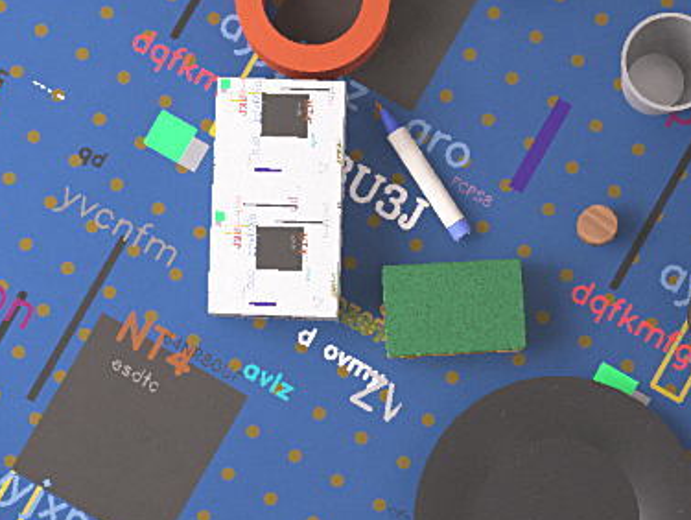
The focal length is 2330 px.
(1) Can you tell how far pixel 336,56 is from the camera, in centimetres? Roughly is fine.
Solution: 173 cm
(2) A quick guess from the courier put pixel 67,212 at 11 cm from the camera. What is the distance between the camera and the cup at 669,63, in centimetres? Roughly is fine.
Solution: 177 cm
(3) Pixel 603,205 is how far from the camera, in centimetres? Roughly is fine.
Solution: 174 cm
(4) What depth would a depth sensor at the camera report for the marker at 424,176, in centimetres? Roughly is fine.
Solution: 175 cm
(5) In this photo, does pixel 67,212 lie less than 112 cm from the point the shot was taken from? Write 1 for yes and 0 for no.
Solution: 0
